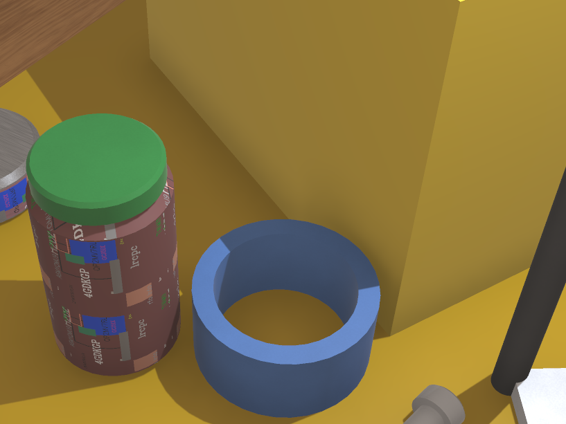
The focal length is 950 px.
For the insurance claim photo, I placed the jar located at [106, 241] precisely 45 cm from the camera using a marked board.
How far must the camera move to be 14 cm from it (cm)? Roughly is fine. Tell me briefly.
That comes to 31 cm.
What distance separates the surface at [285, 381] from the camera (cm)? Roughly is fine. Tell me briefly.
It's 50 cm away.
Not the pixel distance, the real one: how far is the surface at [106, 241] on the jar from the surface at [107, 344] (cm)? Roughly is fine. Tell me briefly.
I get 8 cm.
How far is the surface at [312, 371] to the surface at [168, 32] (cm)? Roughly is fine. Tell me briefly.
31 cm
